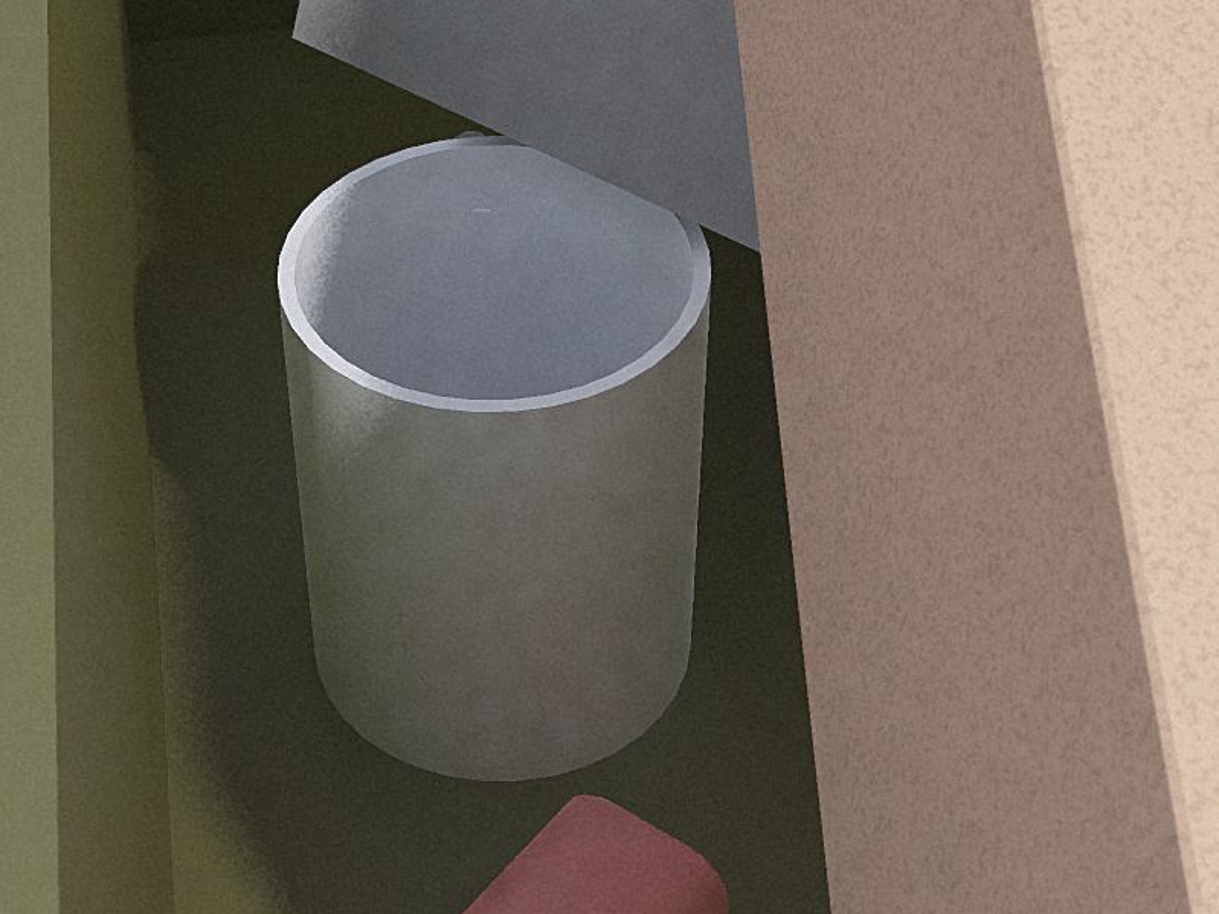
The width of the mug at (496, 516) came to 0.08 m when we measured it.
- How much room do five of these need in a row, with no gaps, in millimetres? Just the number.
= 400
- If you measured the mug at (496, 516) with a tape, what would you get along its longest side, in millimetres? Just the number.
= 133
